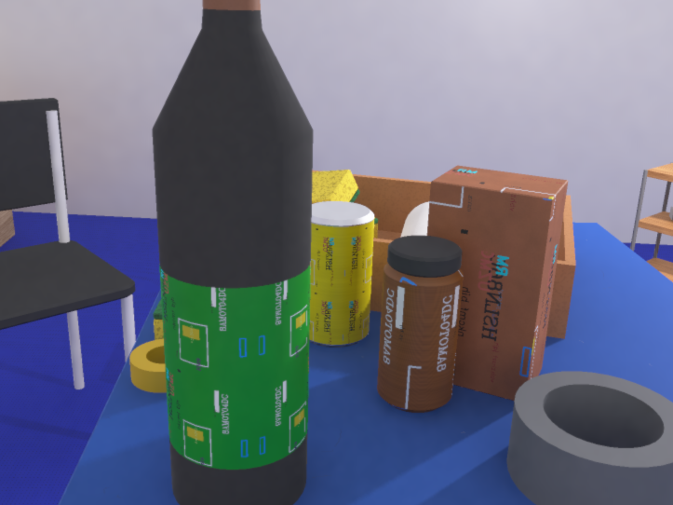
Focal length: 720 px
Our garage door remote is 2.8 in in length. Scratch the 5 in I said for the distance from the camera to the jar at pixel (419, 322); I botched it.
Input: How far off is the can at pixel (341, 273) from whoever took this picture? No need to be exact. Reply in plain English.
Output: The distance between the lens and the can at pixel (341, 273) is 25 in.
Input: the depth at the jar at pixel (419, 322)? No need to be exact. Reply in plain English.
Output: The jar at pixel (419, 322) has a depth from the camera of 21 in.
